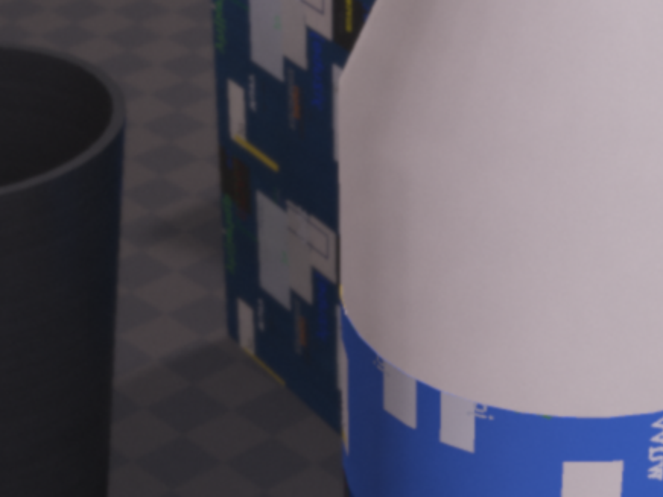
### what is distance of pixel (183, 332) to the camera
60.3 cm

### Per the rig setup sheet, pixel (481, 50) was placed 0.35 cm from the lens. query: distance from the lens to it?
That 0.35 cm doesn't fit this picture. I'd estimate 29 cm.

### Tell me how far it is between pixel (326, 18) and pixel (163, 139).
22.1 cm

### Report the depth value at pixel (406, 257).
30.6 cm

